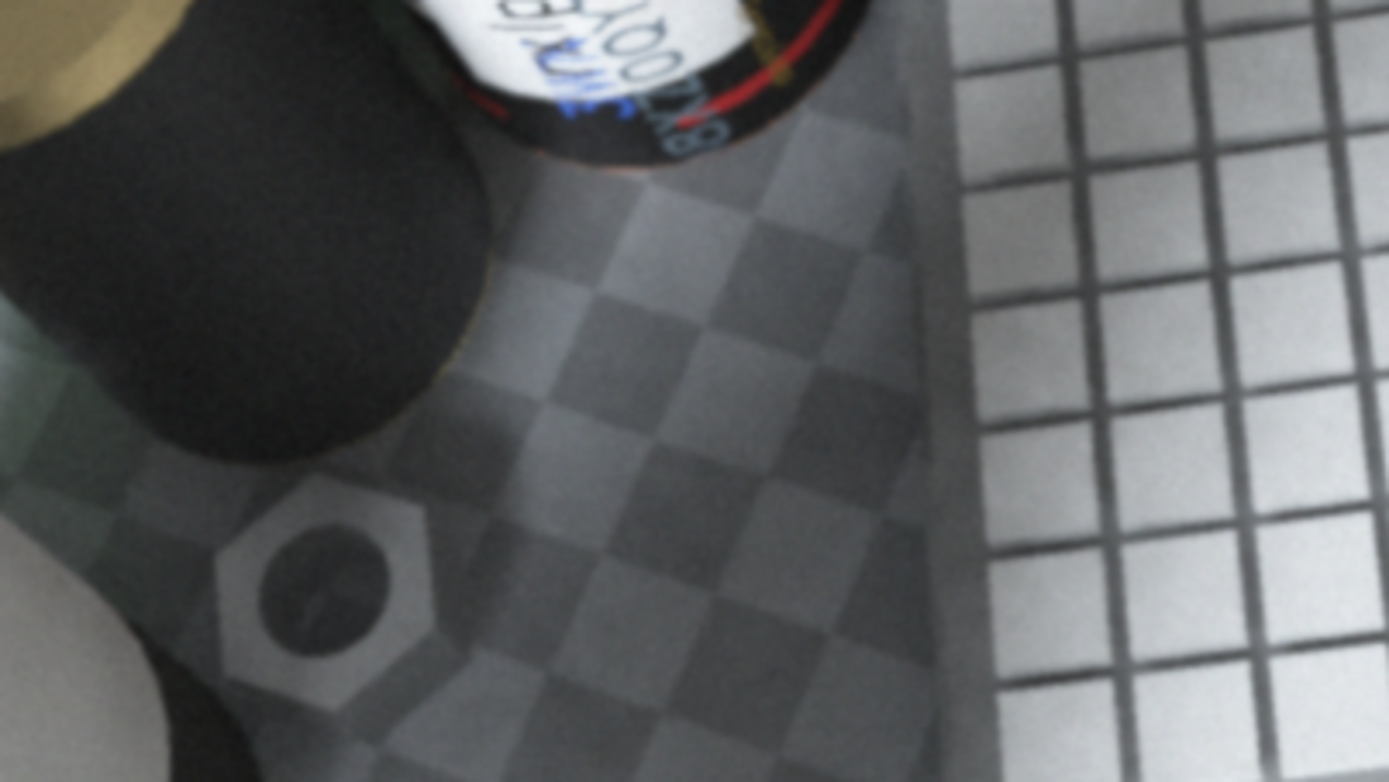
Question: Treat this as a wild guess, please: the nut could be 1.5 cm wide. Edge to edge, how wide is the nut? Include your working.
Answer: Depth ≈ 58.1 cm
Endpoints: (246, 692), (440, 526)
Apparent size = sqrt((440 - 246)^2 + (692 - 526)^2) = 255 px
Focal length ≈ 4020 px
Physical size = depth * apparent size / focal length = 58.1 * 255 / 4020 = 3.7 cm
